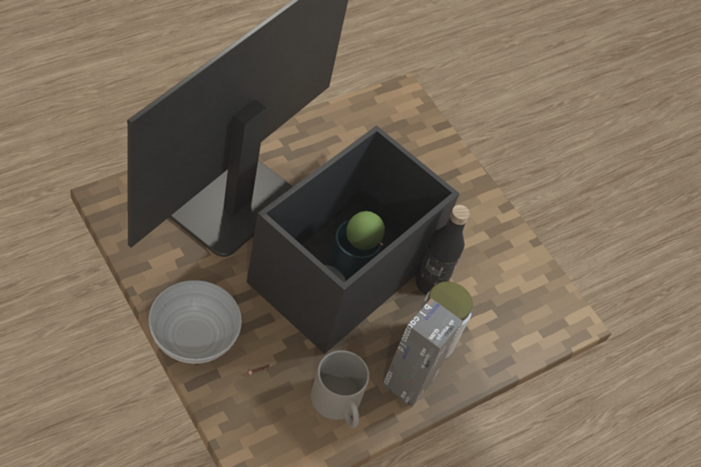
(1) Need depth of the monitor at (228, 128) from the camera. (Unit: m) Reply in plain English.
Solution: 1.87m or so.
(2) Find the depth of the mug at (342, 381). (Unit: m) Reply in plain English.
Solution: Around 1.91m.
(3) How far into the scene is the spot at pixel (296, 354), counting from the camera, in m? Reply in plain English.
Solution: Roughly 1.93m.
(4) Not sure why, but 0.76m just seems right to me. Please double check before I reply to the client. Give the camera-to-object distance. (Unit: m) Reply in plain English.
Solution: Depth: 1.93m.
